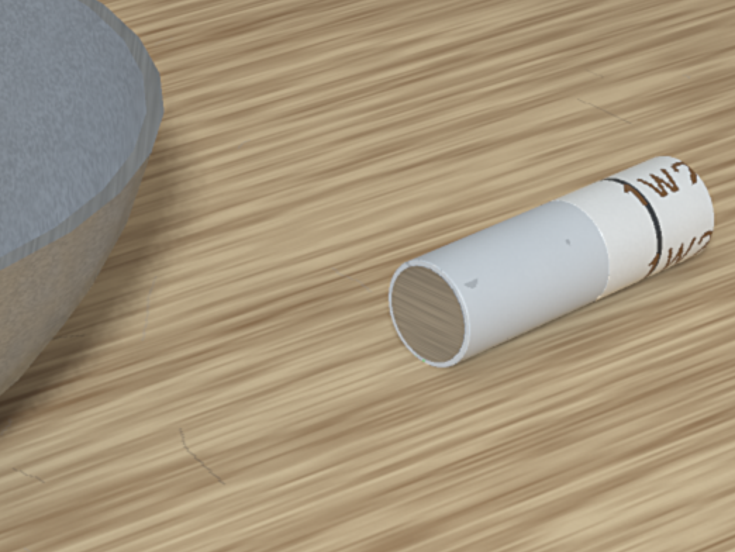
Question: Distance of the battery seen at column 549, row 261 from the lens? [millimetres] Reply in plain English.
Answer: The battery seen at column 549, row 261 sits 681 millimeters from the camera.

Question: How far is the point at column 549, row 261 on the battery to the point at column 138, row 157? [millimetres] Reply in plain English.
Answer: Straight-line distance, the point at column 549, row 261 on the battery to the point at column 138, row 157: 108 millimeters.

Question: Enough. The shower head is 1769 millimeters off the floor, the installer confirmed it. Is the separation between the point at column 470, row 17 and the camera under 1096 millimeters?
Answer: yes

